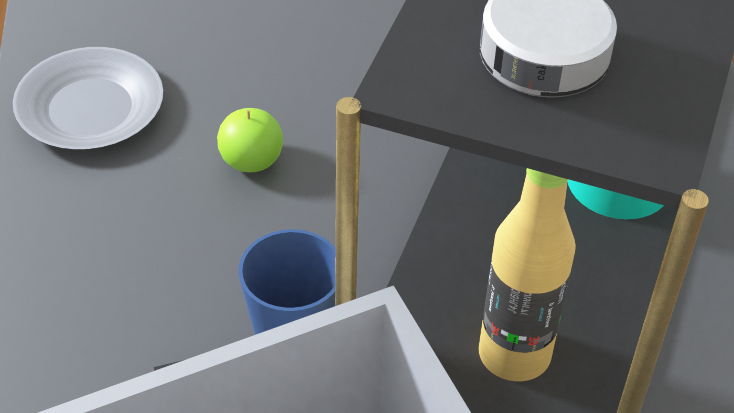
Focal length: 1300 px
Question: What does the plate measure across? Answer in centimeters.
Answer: 14.2 centimetres

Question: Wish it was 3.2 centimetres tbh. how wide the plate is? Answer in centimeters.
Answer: 14.2 centimetres

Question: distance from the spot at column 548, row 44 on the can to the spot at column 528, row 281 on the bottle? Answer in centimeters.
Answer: 21.4 centimetres

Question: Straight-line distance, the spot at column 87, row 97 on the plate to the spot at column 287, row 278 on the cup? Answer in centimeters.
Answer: 33.5 centimetres

